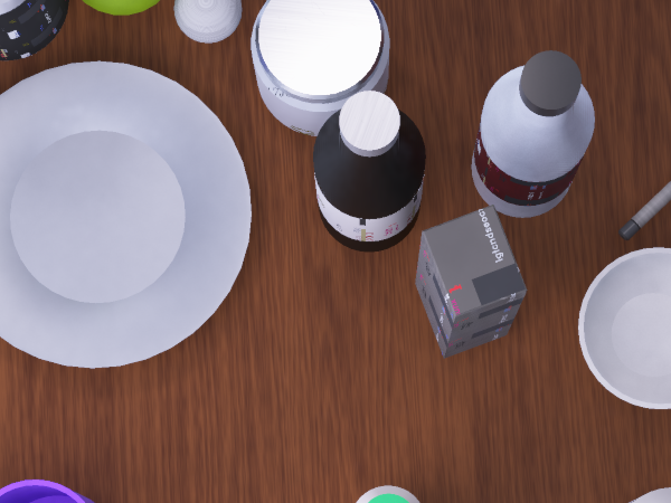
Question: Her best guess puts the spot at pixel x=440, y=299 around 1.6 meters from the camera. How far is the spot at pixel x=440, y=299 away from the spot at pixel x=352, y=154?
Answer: 0.1 meters

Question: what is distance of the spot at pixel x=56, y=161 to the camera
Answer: 1.5 meters

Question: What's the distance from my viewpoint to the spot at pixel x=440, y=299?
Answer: 1.3 meters

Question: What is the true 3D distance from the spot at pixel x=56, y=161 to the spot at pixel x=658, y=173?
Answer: 0.4 meters

